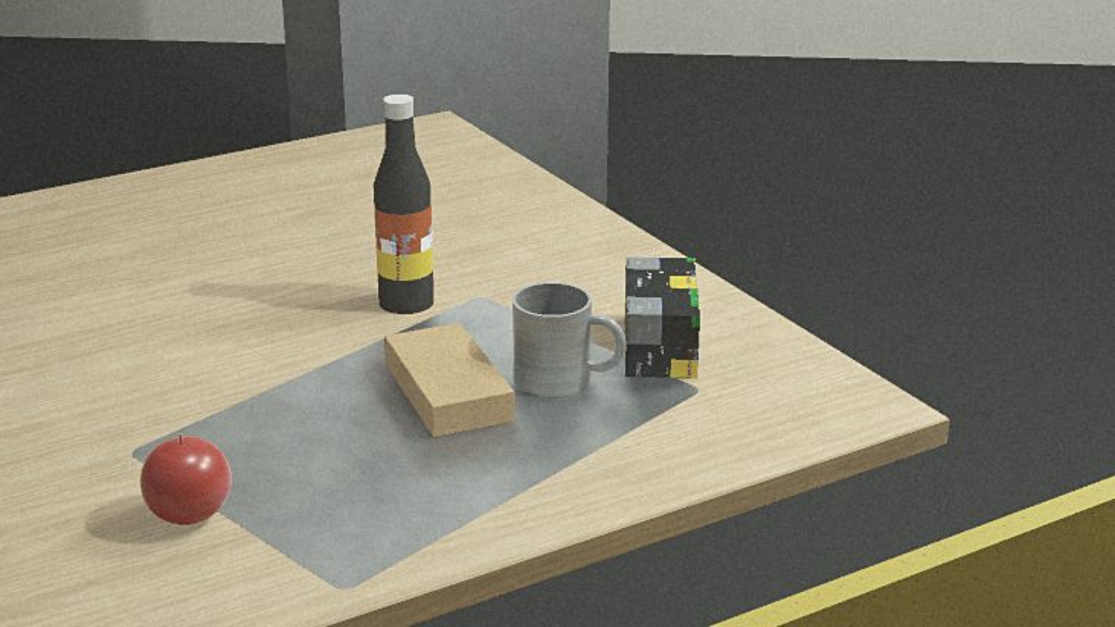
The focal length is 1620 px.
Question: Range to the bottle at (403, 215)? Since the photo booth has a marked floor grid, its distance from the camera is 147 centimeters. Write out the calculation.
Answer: Distance ≈ 147.0 cm (from the question)
No estimate is needed, so the answer is 147.0 cm.
